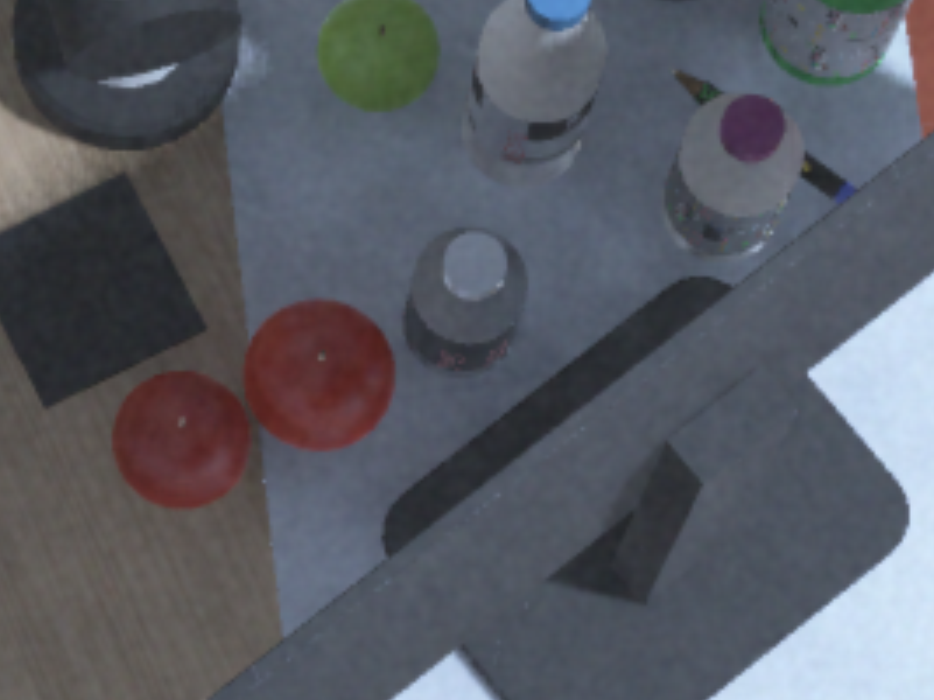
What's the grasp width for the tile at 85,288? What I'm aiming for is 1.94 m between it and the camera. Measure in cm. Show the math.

Depth ≈ 265.6 cm
Endpoints: (3, 331), (166, 250)
Span in pixels = √((166 − 3)² + (331 − 250)²) = 182 px
Focal length ≈ 5380 px
Actual span = depth × span in pixels ÷ focal length = 265.6 × 182 ÷ 5380 = 9.0 cm
